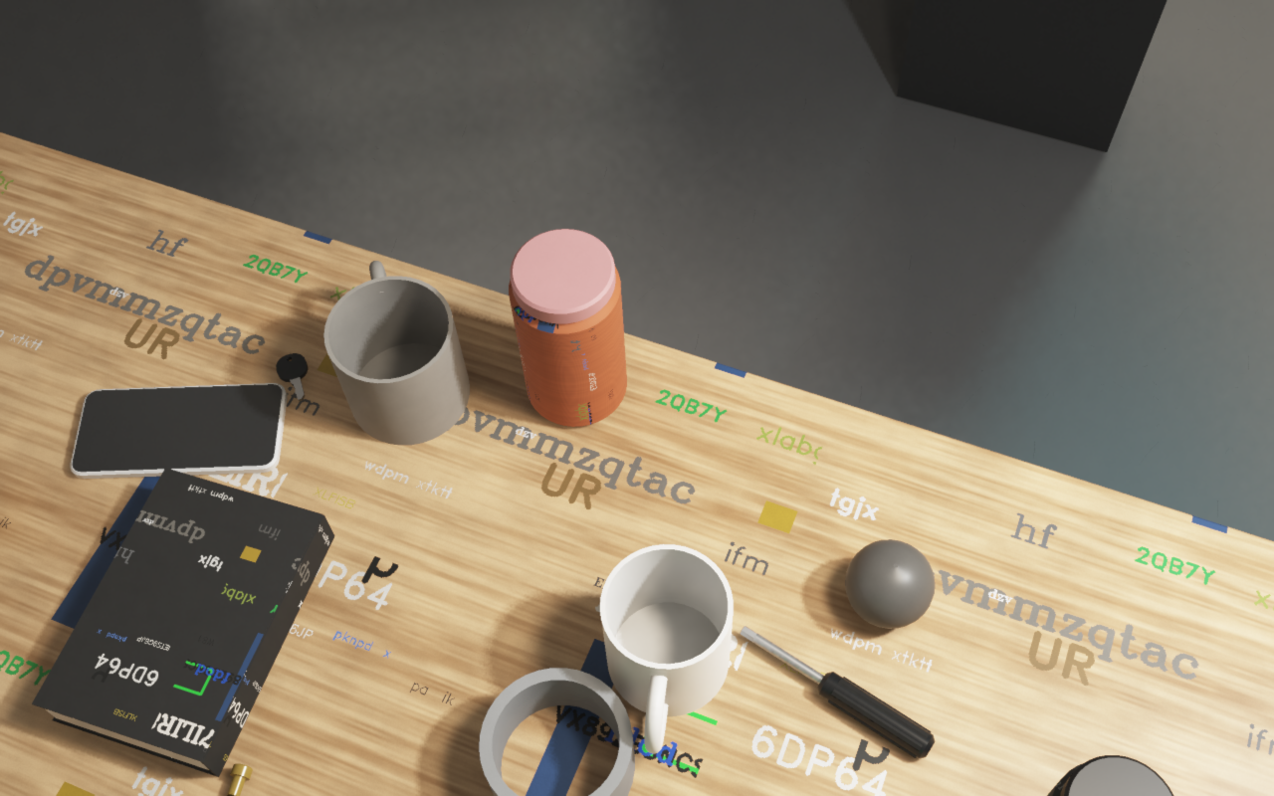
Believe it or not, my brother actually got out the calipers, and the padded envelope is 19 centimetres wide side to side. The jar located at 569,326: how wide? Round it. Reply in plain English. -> About 7 centimetres.
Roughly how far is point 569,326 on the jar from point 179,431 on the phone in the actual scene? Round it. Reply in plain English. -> Approximately 31 centimetres.
